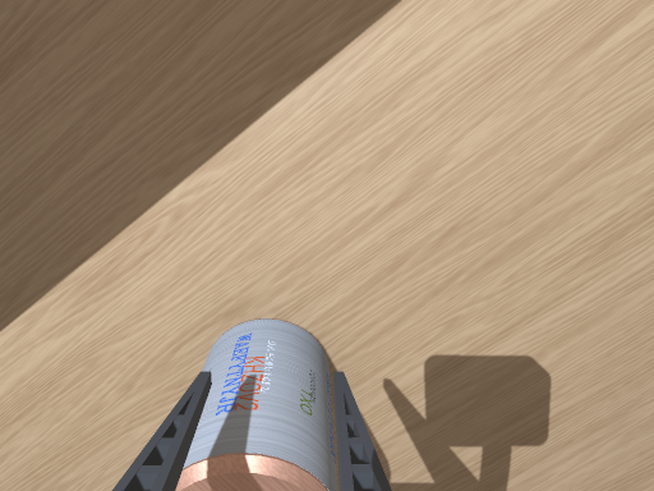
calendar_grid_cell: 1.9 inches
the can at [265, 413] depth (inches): 7.2
